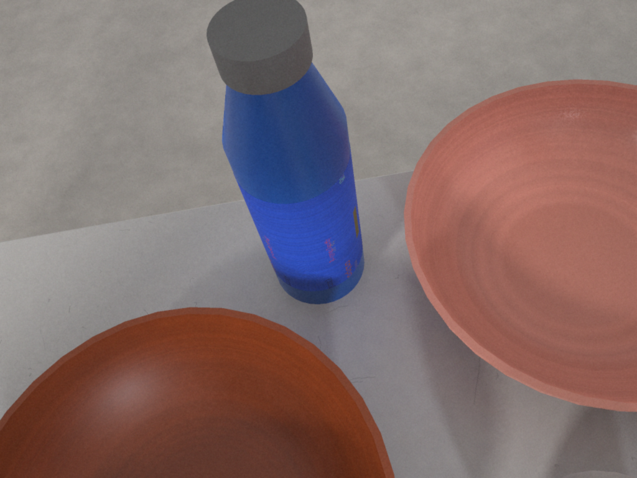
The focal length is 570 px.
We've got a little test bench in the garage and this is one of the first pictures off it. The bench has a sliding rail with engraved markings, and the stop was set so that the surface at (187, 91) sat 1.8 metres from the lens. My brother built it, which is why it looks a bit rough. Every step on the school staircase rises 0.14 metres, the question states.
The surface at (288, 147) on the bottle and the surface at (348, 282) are 0.13 metres apart.
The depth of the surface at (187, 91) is 1.8 metres.
